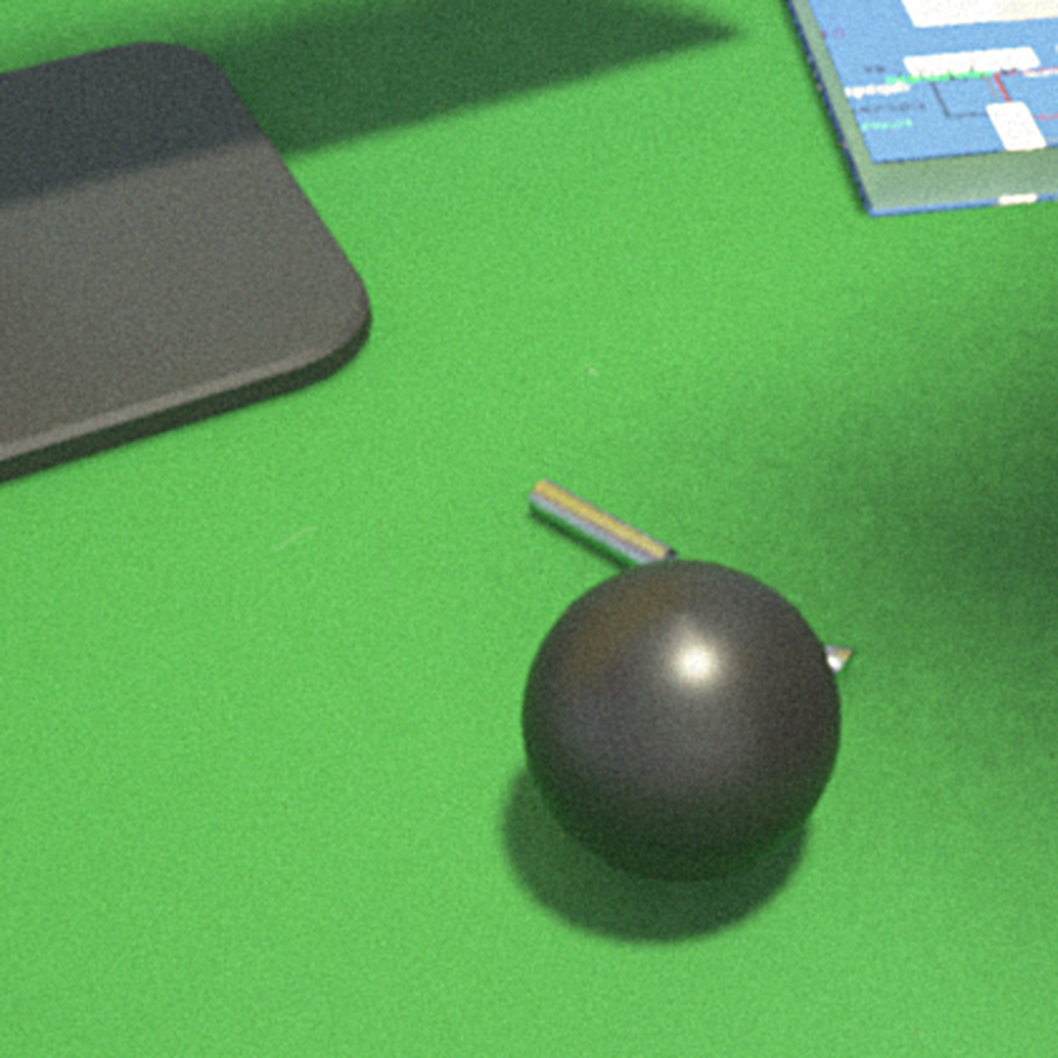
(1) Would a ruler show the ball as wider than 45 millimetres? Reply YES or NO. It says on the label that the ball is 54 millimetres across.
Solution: YES.
